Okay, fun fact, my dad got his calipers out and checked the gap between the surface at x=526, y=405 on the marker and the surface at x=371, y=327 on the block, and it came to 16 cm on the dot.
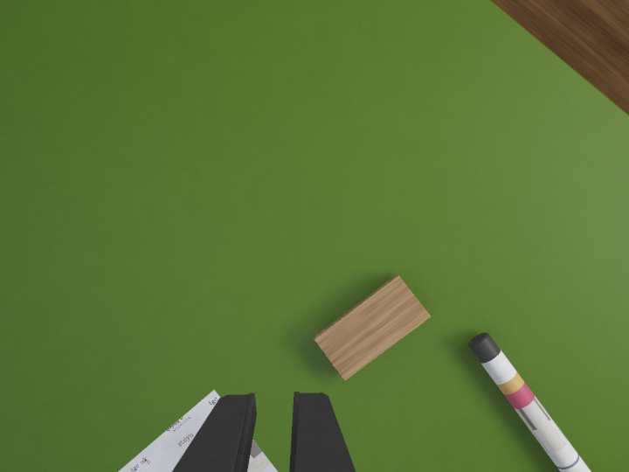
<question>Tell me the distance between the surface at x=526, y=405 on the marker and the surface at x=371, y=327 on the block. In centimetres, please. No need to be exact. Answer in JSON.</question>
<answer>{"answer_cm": 16}</answer>
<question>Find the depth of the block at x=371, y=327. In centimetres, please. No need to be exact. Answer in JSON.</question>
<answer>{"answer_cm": 42}</answer>
